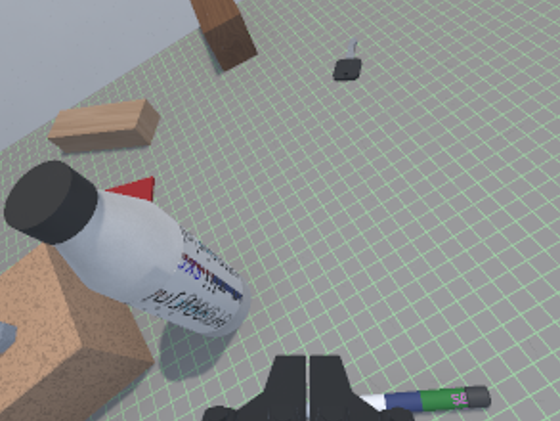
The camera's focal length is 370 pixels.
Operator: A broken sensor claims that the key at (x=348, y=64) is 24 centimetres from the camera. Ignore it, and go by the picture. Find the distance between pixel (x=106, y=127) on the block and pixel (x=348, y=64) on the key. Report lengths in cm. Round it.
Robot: 23 centimetres.
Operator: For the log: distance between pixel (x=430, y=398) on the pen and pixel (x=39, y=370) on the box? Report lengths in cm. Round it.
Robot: 21 centimetres.
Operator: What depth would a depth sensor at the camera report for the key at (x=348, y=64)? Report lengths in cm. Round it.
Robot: 34 centimetres.
